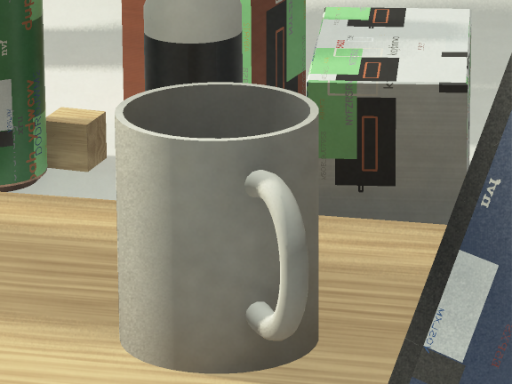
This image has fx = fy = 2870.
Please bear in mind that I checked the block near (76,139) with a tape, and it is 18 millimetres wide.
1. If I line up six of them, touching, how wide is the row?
108 millimetres.
